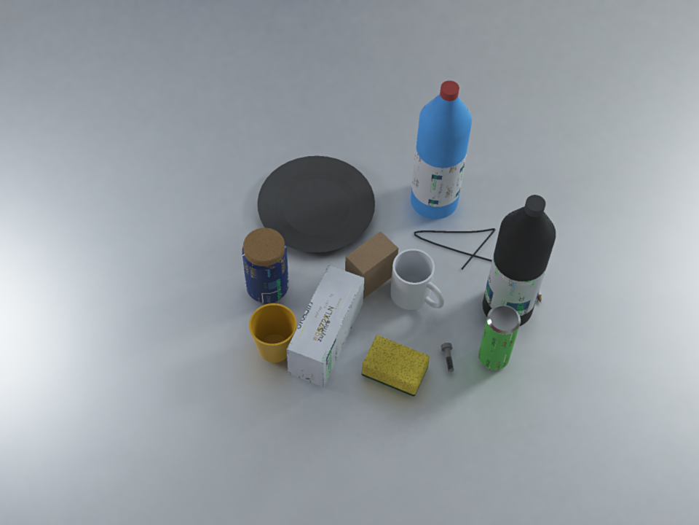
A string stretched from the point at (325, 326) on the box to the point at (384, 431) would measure 0.2 m.
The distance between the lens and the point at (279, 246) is 1.9 m.
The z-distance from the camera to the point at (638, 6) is 2.3 m.
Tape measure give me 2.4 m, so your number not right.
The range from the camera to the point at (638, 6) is 2.4 m.
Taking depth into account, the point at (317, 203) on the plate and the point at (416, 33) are 0.5 m apart.
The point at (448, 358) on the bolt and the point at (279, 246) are 0.3 m apart.
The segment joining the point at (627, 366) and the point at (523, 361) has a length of 0.2 m.
